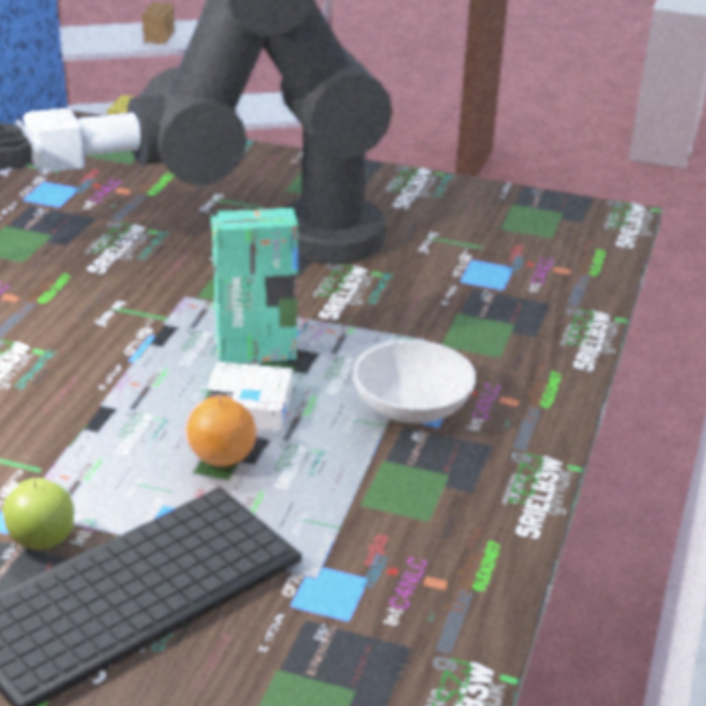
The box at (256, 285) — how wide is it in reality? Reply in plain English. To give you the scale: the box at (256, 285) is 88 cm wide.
I think there's been a mix-up: it looks like 88 mm, not 88 cm.
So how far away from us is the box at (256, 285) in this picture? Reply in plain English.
Close to 1476 mm.
